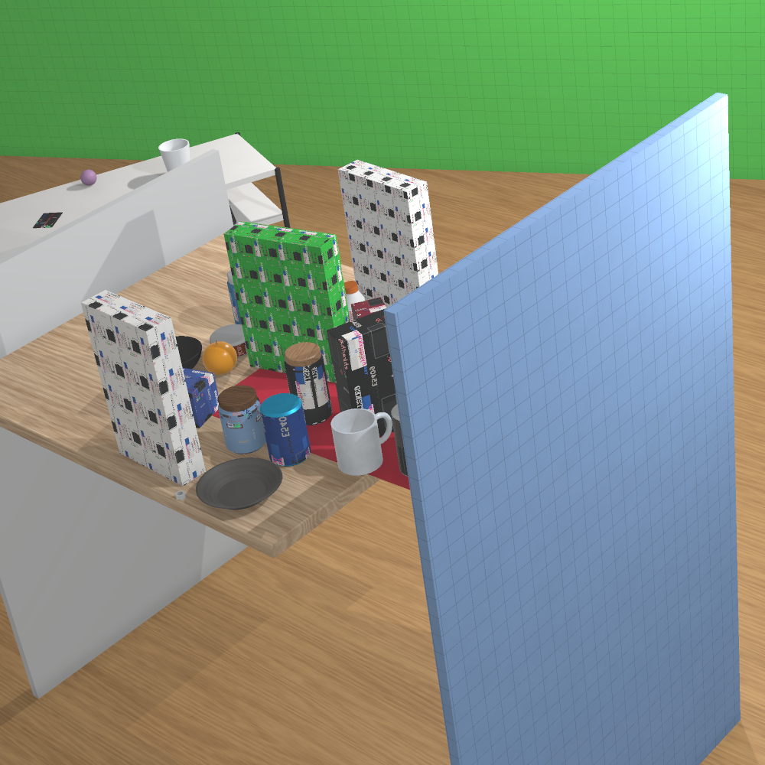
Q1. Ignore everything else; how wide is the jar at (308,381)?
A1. Roughly 0.07 m

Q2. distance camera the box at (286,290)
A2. Roughly 2.99 m

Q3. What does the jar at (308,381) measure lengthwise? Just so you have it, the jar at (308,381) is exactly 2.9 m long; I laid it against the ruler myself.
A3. 2.9 m can't be right. It looks like about 0.15 m.

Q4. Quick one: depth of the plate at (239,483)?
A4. Roughly 2.8 m

